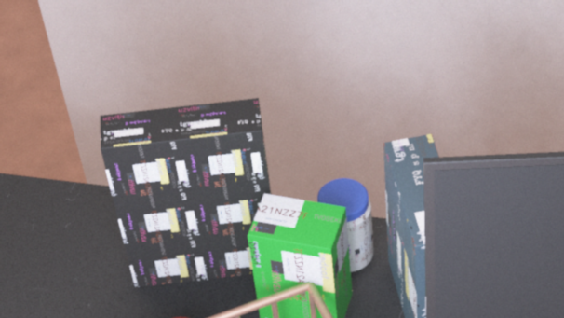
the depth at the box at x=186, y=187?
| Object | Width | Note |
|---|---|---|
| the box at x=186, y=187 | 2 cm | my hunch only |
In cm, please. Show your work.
Physical size ≈ 18.0 cm
Edges: (114, 201), (269, 183)
Size in pixels = √((269 - 114)² + (201 - 183)²) = 156 px
Focal length ≈ 1540 px
Depth = focal length × physical size / size in pixels = 1540 × 18.0 / 156 = 177.7 cm
